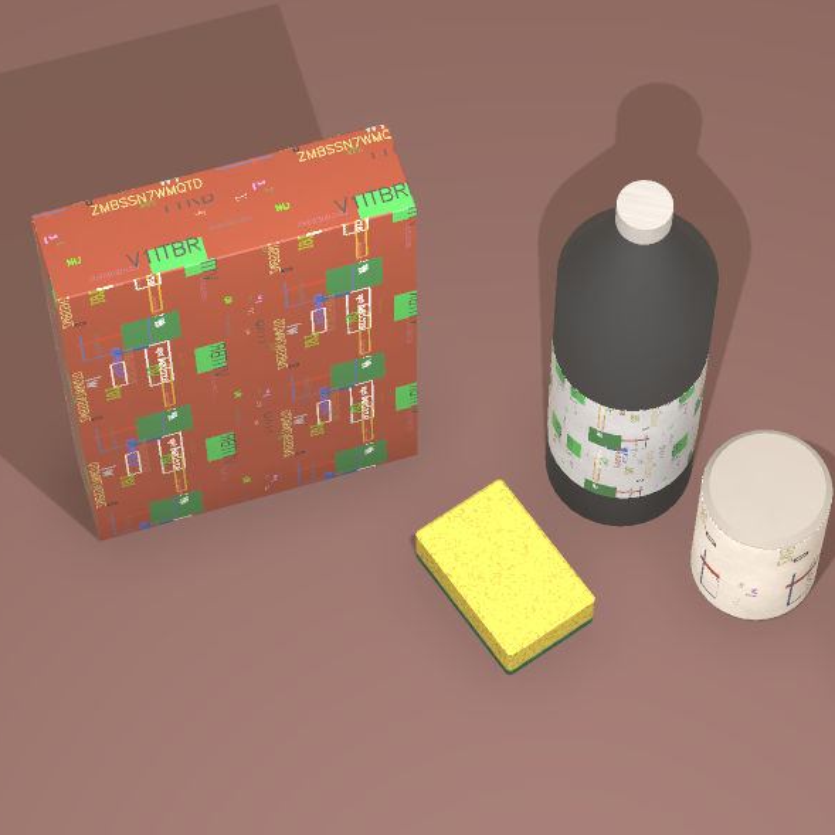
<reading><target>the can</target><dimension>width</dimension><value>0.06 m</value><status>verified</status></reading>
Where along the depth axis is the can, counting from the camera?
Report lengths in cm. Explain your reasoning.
Actual span: about 6.0 cm (given)
Edges: (697, 514), (823, 535)
Span in the image = sqrt((823 - 697)^2 + (535 - 514)^2) = 128 px
Focal length: about 3790 px
Distance from the camera = focal length * actual span / span in the image = 3790 * 6.0 / 128 = 177.7 cm
